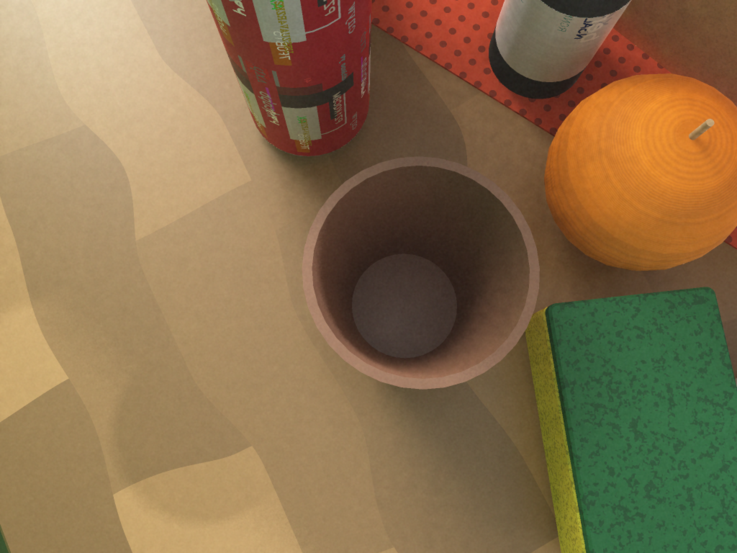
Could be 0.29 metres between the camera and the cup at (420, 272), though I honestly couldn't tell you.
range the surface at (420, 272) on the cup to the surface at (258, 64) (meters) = 0.106
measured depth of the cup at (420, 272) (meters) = 0.253
